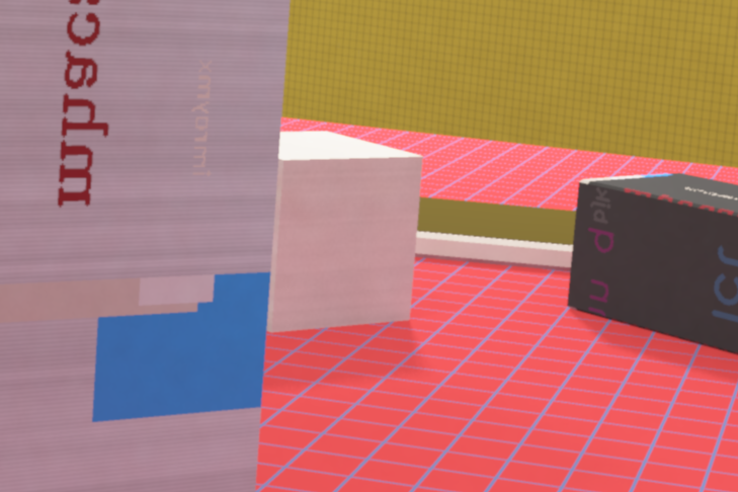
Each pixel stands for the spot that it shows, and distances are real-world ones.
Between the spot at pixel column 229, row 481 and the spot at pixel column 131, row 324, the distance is 32 millimetres.
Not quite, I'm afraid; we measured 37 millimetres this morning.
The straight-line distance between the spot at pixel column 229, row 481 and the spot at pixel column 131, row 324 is 37 millimetres.
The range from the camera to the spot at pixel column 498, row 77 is 5004 millimetres.
